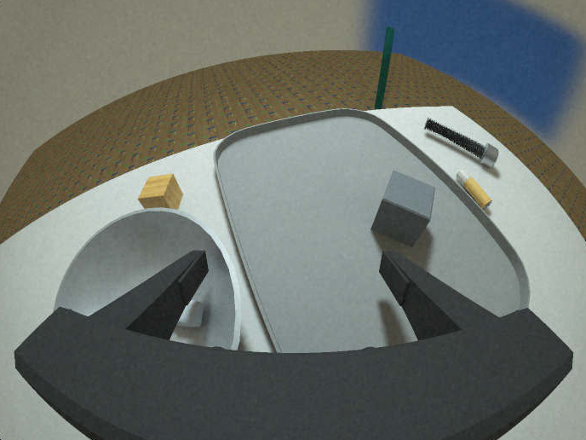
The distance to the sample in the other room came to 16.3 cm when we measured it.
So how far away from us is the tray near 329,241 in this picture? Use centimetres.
Its depth is about 16.6 cm.
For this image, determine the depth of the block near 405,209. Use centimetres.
Maybe 13.8 cm.
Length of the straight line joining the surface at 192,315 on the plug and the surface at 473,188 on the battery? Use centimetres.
27.4 cm
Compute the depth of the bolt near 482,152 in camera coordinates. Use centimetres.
It's roughly 21.8 cm from the lens.
